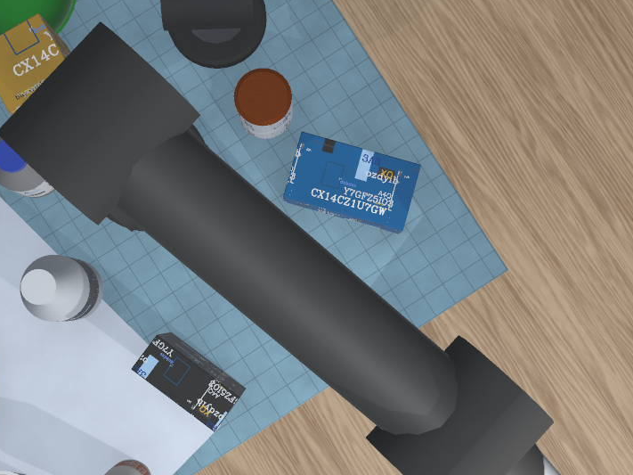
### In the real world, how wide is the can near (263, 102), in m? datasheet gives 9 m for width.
Roughly 0.05 m. The 9 m figure must have the wrong number or unit.

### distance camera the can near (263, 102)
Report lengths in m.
1.64 m

